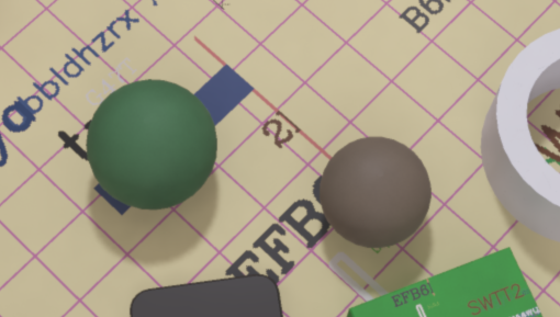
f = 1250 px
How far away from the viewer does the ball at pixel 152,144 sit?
Looks like 23.9 inches.

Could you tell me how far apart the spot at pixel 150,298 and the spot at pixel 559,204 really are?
About 8.3 inches apart.

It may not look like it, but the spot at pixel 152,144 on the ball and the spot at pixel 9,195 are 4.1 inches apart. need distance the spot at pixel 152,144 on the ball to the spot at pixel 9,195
From what you told me, 4.1 inches.

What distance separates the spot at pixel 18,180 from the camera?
It's 26.5 inches away.

